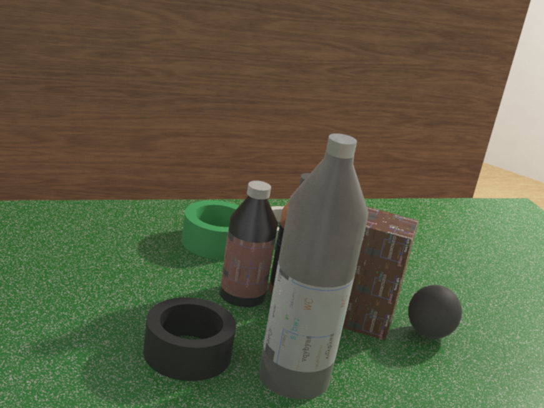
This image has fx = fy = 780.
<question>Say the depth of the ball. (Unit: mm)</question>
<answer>roughly 1045 millimetres</answer>
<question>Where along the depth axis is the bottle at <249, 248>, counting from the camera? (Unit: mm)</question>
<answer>roughly 1032 millimetres</answer>
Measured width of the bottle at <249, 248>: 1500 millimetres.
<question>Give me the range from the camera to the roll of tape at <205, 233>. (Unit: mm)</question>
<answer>roughly 1160 millimetres</answer>
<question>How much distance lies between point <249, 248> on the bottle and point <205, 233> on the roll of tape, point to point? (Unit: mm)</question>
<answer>roughly 151 millimetres</answer>
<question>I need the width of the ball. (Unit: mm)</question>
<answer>roughly 72 millimetres</answer>
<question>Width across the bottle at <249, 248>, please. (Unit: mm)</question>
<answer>Roughly 63 millimetres. The 1500 millimetres figure must have the wrong number or unit.</answer>
